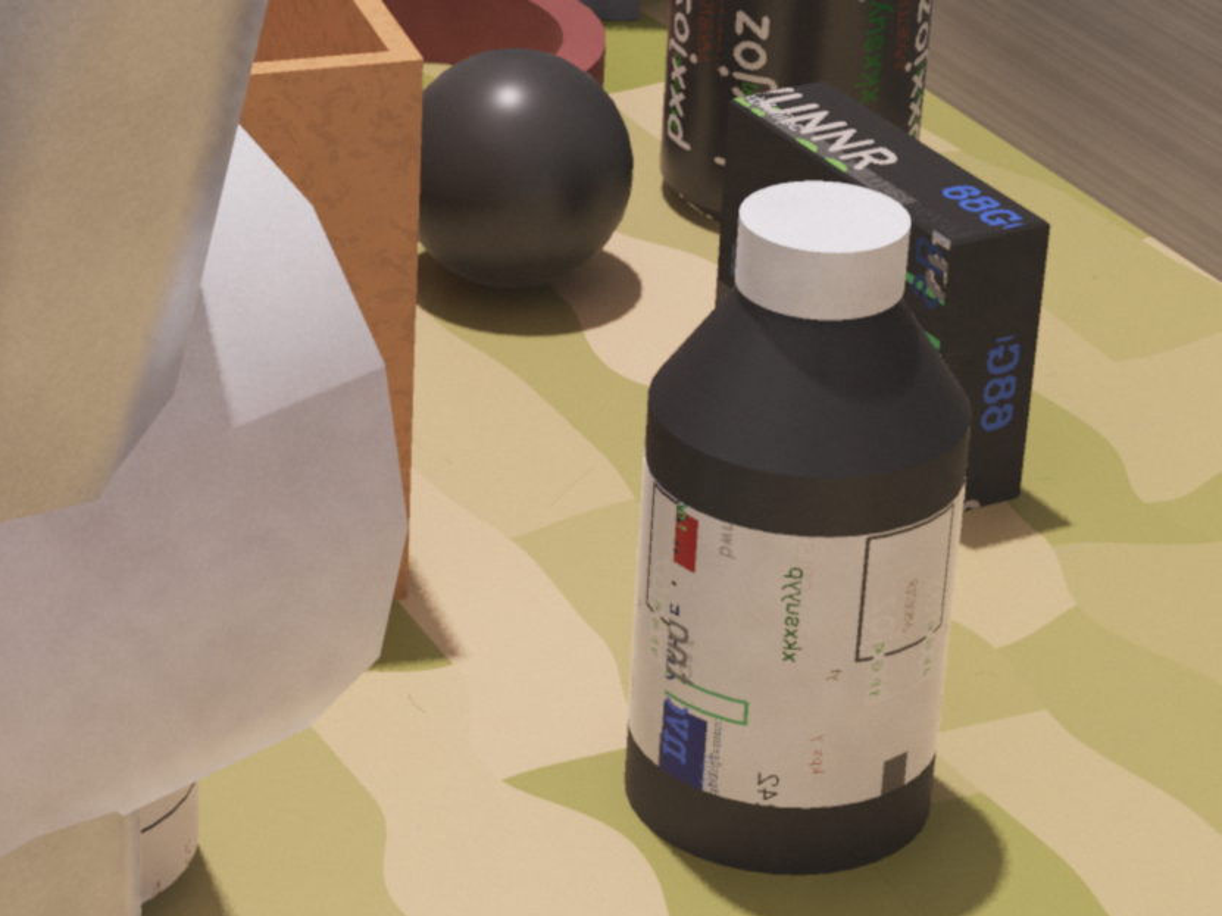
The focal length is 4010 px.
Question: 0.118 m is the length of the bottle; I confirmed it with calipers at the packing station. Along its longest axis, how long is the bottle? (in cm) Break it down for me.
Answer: Actual size = 11.8 cm, as given
No estimate is needed, so the answer is 11.8 cm.
